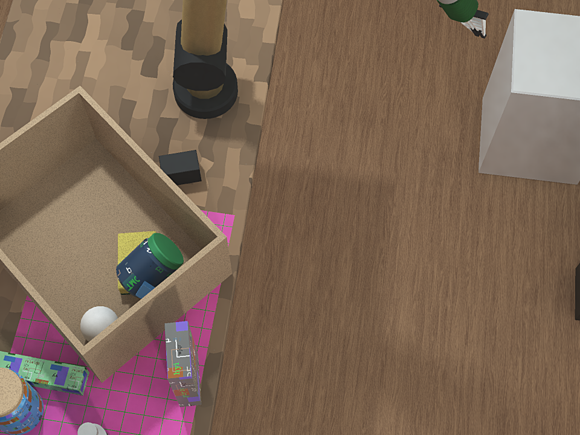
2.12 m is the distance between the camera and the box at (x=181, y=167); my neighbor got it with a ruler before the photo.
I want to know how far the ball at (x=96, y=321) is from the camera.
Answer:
About 1.94 m.
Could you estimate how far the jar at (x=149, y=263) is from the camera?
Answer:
About 1.91 m.
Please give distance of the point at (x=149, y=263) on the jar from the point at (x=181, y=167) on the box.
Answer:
About 0.3 m.
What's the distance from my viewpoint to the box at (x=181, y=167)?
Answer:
2.12 m.
